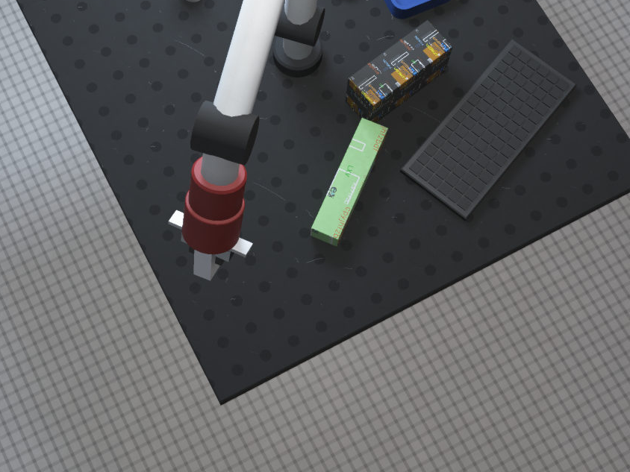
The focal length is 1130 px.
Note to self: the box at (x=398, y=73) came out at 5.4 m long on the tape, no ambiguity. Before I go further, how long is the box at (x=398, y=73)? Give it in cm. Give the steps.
5.4 m can't be right, so I'll go by the picture.
Depth ≈ 179.7 cm
Edge pixels: (351, 108), (444, 39)
Size in pixels = √((444 - 351)² + (108 - 39)²) = 116 px
True size = depth · size in pixels / focal length = 179.7 · 116 / 1130 = 18.4 cm
